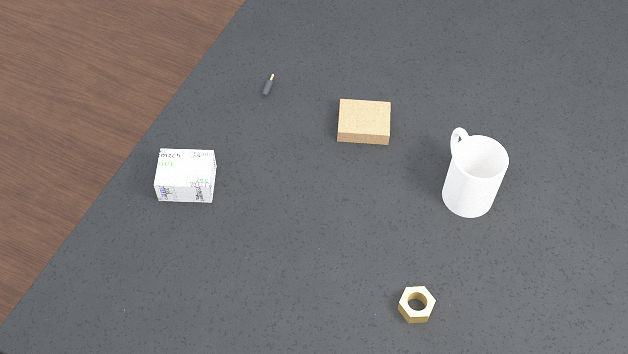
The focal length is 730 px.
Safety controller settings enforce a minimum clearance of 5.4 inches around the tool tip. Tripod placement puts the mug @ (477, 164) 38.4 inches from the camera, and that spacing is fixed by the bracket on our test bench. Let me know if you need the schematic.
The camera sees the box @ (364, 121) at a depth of 40.4 inches.
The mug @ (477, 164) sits 38.4 inches from the camera.
